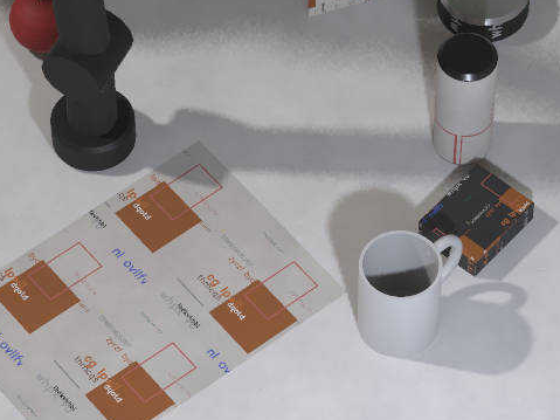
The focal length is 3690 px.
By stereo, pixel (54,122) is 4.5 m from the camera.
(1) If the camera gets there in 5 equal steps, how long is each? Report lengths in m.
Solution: 0.9 metres.
